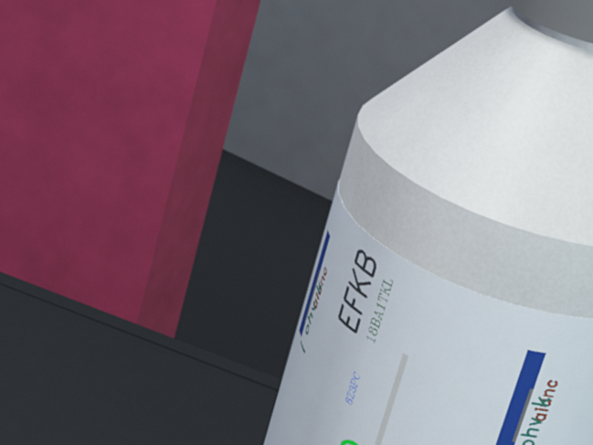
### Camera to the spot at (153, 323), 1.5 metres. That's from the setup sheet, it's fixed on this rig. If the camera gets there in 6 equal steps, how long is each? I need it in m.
0.25 metres.

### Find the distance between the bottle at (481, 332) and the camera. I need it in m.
0.297 metres.

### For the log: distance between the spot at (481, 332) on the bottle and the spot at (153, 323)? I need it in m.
1.212 metres.

